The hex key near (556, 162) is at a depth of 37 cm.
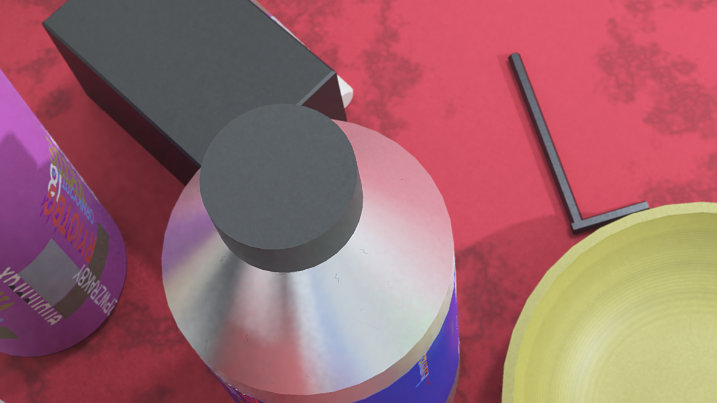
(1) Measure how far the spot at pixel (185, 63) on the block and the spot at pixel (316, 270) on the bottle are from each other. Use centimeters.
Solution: 12.3
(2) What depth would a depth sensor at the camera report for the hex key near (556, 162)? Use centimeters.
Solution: 37
